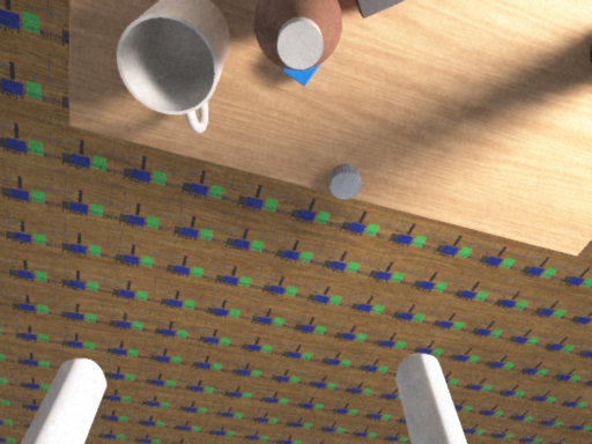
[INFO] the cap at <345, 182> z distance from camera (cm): 54
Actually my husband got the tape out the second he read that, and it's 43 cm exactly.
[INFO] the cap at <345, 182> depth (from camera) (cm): 43
